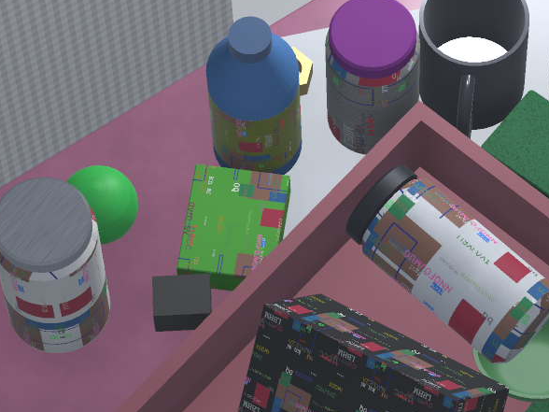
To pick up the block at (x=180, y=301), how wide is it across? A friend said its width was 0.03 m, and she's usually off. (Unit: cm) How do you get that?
Depth ≈ 235.4 cm
Edge pixels: (153, 304), (210, 301)
Apparent size = √((210 - 153)² + (304 - 301)²) = 57 px
Focal length ≈ 3340 px
True size = depth × apparent size / focal length = 235.4 × 57 / 3340 = 4.0 cm
